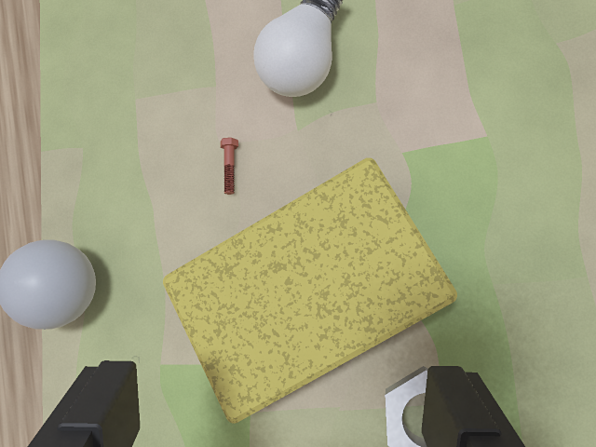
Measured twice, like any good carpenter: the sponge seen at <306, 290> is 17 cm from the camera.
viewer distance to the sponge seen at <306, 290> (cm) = 17
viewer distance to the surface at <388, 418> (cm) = 17
